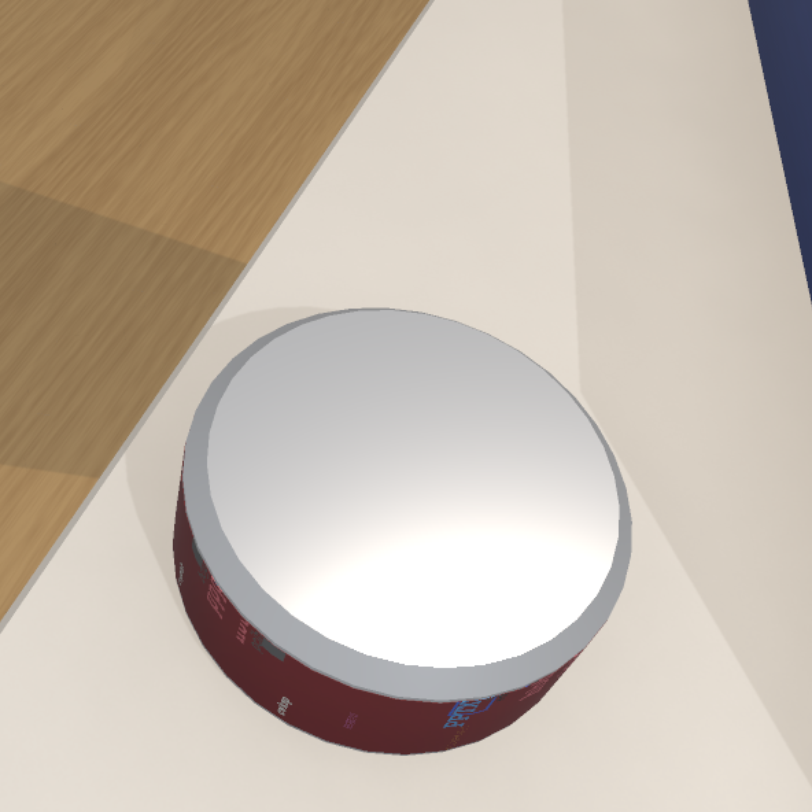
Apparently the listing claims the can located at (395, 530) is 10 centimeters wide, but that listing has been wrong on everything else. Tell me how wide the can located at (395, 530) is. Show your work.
Distance from the camera ≈ 20.9 cm
Edge pixels: (215, 378), (562, 675)
Size in the image = √((562 - 215)² + (675 - 378)²) = 457 px
Focal length ≈ 1150 px
True size = distance from the camera × size in the image / focal length = 20.9 × 457 / 1150 = 8.3 cm
